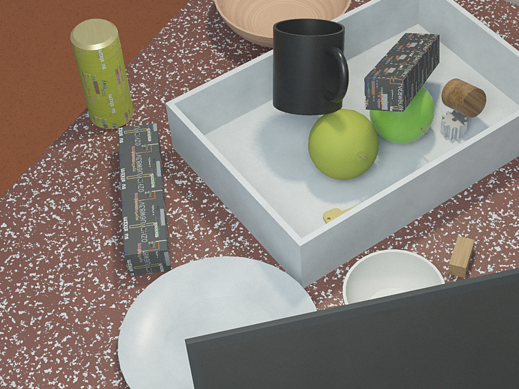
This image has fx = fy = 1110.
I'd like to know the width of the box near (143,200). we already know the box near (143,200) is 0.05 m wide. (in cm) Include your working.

True span = 5.0 cm (given)
There's nothing to calculate: the width is 5.0 cm.
